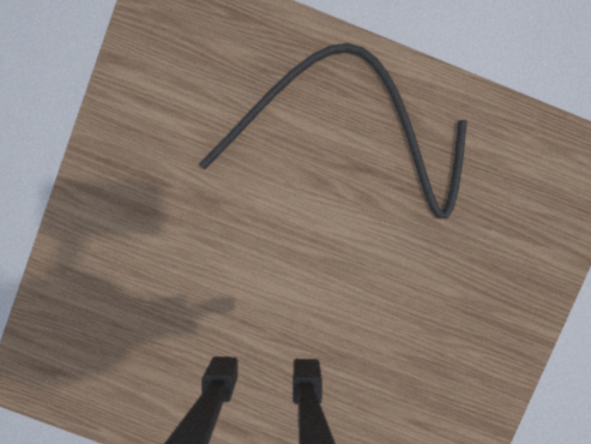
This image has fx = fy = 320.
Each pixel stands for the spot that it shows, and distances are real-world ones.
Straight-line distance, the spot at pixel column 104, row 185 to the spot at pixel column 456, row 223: 10.2 inches.
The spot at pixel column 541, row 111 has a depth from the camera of 9.2 inches.
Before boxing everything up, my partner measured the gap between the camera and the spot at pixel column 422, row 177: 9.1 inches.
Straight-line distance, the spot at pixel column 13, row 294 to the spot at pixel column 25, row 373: 2.4 inches.
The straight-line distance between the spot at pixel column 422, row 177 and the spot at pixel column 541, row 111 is 3.9 inches.
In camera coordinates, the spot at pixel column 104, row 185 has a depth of 9.3 inches.
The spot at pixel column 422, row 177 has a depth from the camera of 9.1 inches.
